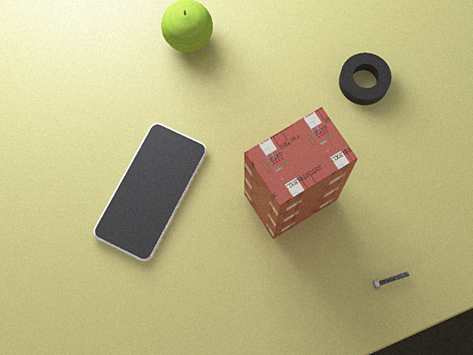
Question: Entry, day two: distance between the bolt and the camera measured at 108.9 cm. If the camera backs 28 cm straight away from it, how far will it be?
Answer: 136.9 cm

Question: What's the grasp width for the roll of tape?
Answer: 8 cm

